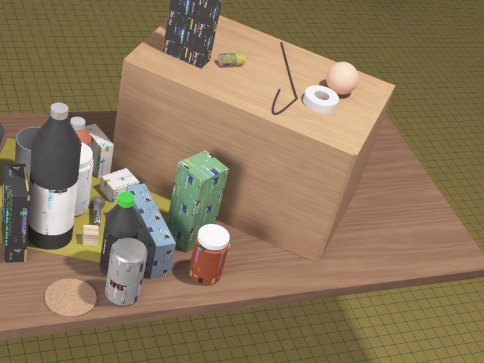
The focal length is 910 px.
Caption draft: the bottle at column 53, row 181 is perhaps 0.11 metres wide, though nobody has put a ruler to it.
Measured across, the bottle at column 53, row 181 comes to 0.09 metres.
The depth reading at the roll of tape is 1.8 metres.
